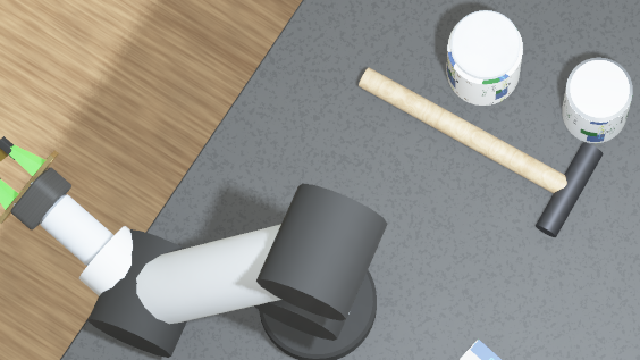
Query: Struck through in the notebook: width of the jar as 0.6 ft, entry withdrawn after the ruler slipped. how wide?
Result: approximately 0.3 ft
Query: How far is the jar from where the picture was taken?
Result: approximately 12.9 ft
